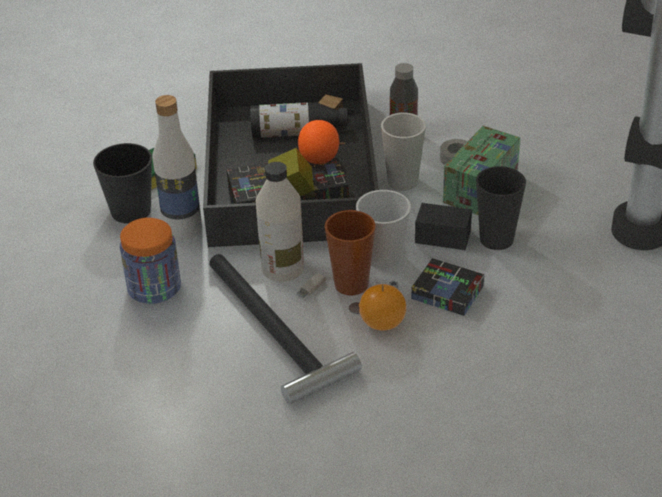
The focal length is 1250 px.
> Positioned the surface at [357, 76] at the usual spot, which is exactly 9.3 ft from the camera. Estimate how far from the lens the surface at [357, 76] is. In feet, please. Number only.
9.3
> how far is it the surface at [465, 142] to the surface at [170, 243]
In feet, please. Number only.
2.4
